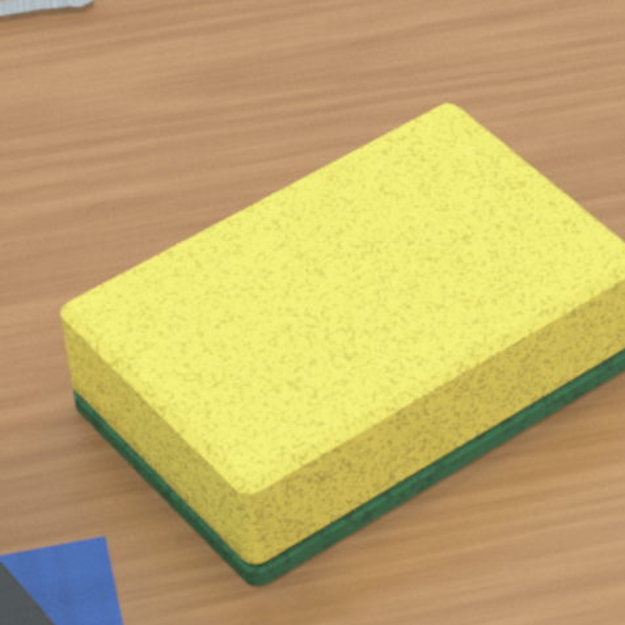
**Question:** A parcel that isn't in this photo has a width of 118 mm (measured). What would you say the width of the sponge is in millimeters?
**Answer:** 73 millimetres

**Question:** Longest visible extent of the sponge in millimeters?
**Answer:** 110 millimetres

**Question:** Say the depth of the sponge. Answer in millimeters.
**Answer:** 622 millimetres

